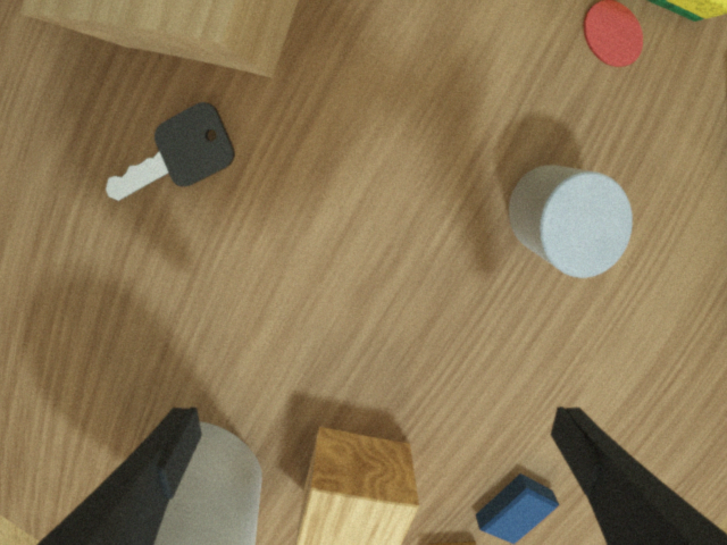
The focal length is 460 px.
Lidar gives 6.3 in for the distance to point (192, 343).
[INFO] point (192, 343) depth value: 6.3 in
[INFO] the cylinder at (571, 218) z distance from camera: 4.6 in
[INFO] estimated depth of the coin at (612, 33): 5 in
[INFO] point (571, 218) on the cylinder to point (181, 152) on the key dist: 4.7 in
